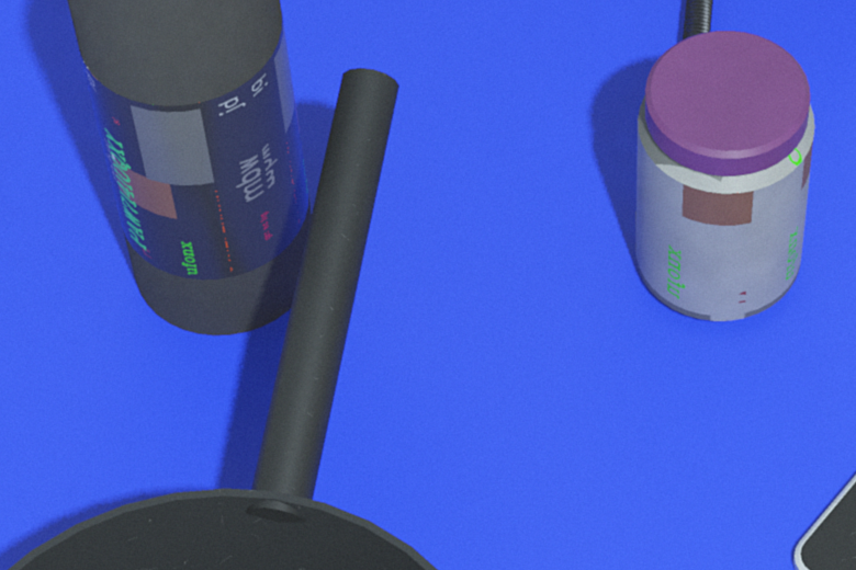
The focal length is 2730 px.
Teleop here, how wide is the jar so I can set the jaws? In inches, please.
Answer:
2.6 in.
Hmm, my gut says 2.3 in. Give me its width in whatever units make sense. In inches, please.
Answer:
2.6 in.
